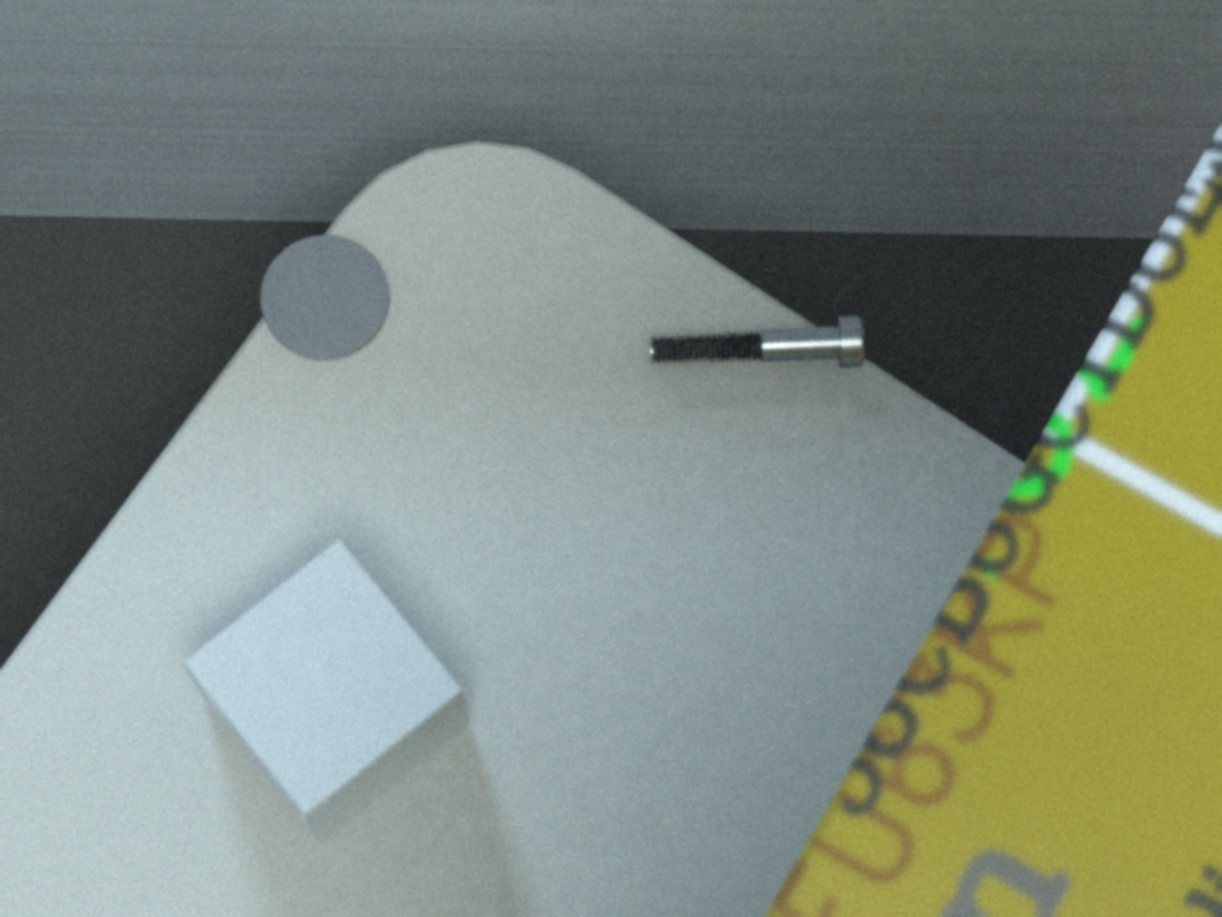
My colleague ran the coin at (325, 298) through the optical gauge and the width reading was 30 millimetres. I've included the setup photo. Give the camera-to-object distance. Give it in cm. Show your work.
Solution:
Physical span ≈ 3.0 cm, as given
Endpoints: (268, 326), (383, 269)
Apparent span = √((383 − 268)² + (326 − 269)²) = 128 px
Focal length ≈ 3440 px
Depth = focal length × physical span / apparent span = 3440 × 3.0 / 128 = 80.6 cm
